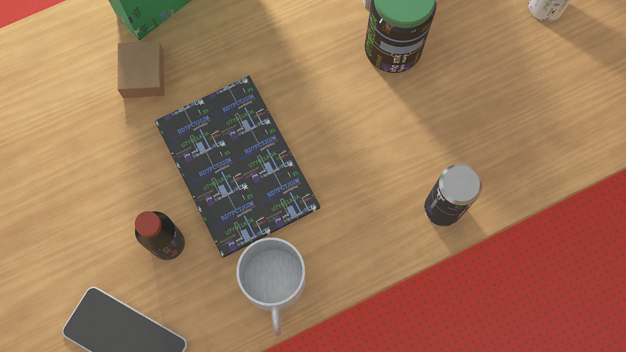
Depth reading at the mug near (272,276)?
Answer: 39.5 inches
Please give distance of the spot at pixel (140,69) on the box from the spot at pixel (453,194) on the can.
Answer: 18.7 inches
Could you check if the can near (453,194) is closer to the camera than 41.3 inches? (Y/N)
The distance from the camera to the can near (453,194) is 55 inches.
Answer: N
